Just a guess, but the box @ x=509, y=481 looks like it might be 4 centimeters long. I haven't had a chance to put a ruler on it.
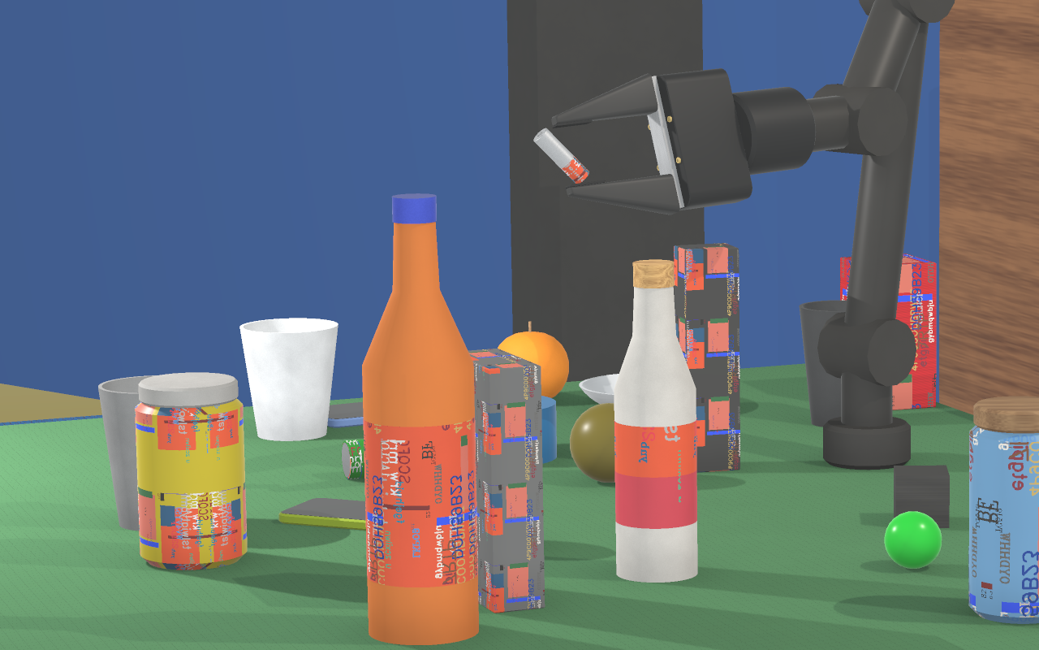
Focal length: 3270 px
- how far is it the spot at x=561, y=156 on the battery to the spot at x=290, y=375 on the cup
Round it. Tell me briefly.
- Roughly 48 centimeters.
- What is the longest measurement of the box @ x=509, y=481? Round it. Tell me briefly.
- Roughly 18 centimeters at its longest.
